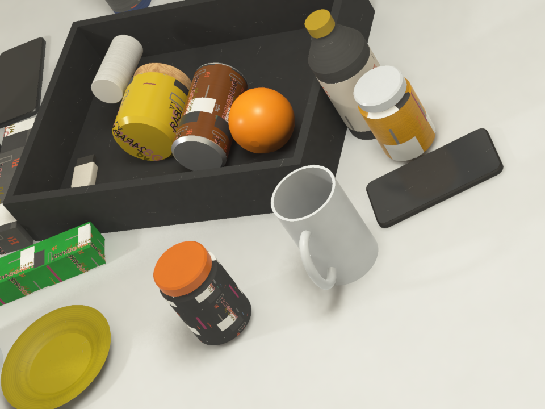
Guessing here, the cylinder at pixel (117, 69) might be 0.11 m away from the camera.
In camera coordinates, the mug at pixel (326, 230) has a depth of 1.64 m.
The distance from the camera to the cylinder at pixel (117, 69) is 1.96 m.
